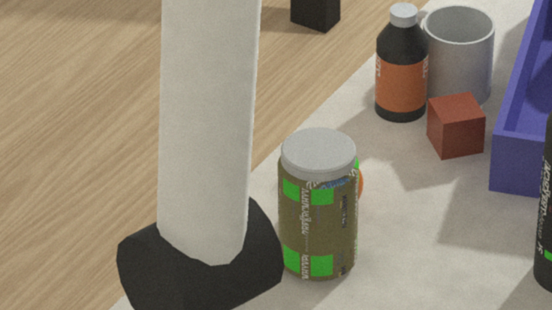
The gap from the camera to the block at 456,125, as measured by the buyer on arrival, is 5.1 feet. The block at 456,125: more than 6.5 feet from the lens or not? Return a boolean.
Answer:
false
